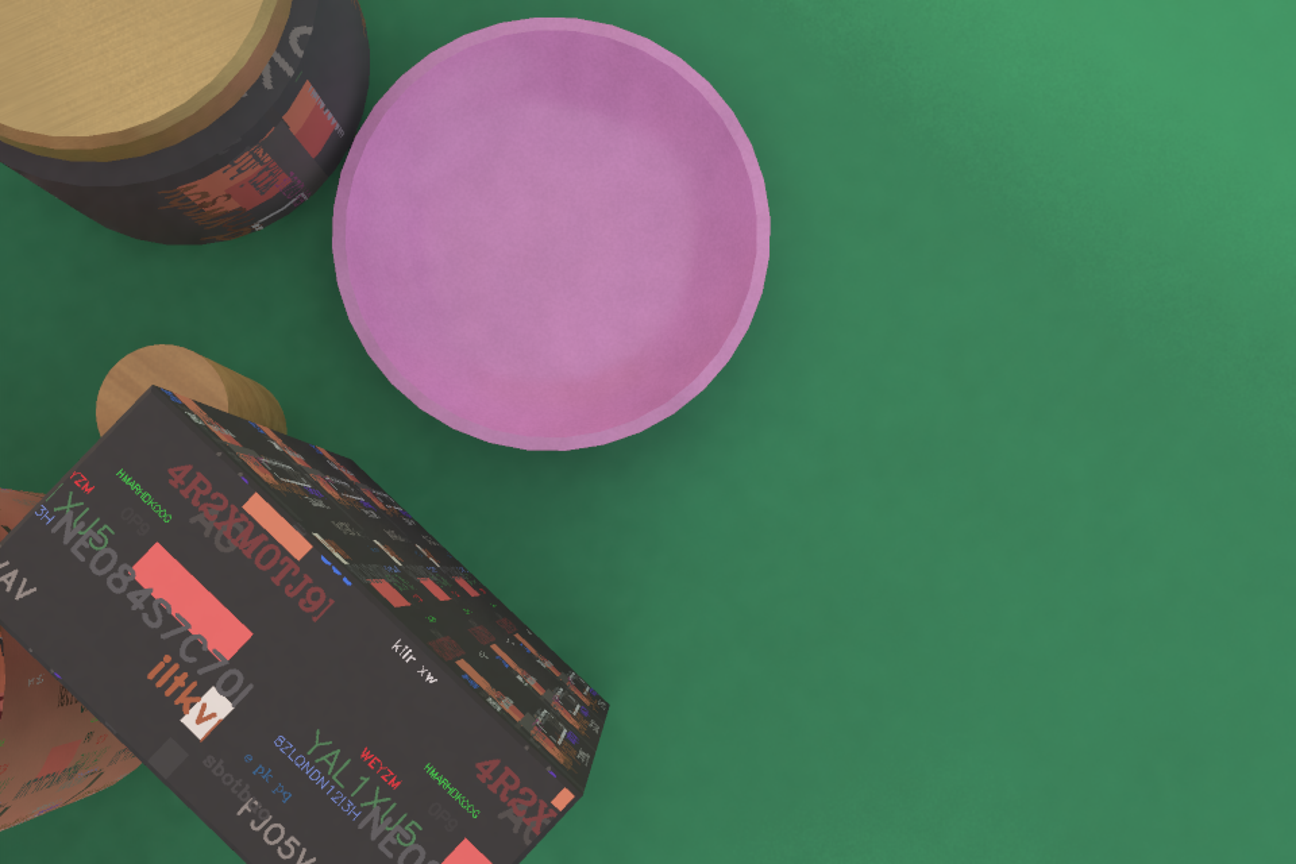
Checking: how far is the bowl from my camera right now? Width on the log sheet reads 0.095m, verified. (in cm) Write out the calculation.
Actual size ≈ 9.5 cm (given)
Edge pixels: (332, 234), (768, 234)
Apparent size = 768 − 332 = 436 px
Focal length ≈ 1900 px
Depth = focal length × actual size / apparent size = 1900 × 9.5 / 436 = 41.4 cm
